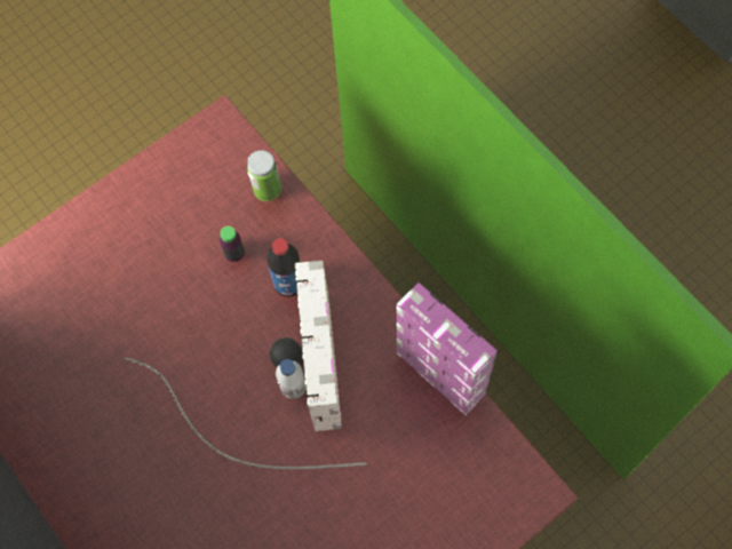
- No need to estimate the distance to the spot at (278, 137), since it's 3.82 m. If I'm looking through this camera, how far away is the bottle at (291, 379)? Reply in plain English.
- 2.43 m.
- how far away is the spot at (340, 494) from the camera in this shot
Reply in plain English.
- It's 2.46 m away.
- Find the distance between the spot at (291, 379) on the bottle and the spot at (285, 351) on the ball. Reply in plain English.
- Straight line: 0.1 m.
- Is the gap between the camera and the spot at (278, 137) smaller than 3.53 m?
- no
